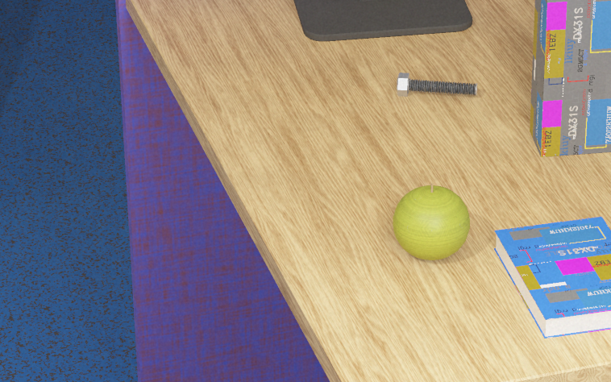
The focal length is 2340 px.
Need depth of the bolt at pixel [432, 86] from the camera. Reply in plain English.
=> Seen from the camera, the bolt at pixel [432, 86] lies at a depth of 285 centimetres.
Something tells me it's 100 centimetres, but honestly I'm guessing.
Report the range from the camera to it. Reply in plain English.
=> The bolt at pixel [432, 86] is at a depth of 285 centimetres.
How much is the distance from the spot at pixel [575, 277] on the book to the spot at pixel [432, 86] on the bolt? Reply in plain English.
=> Straight-line distance, the spot at pixel [575, 277] on the book to the spot at pixel [432, 86] on the bolt: 46 centimetres.
